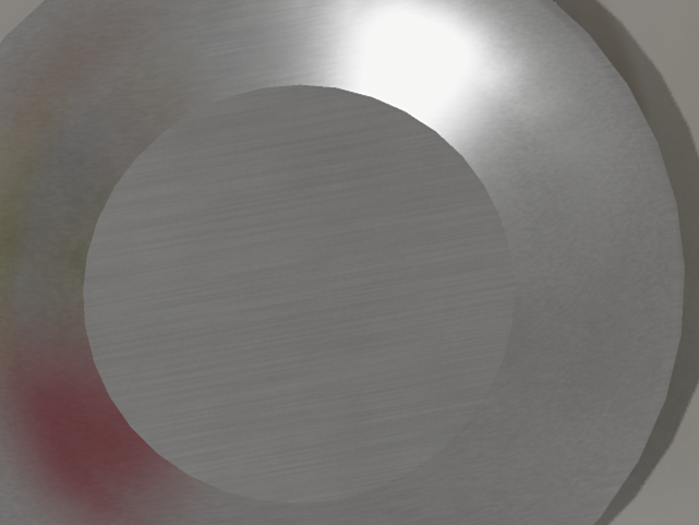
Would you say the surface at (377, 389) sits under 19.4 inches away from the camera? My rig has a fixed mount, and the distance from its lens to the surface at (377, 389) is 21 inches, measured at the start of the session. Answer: no
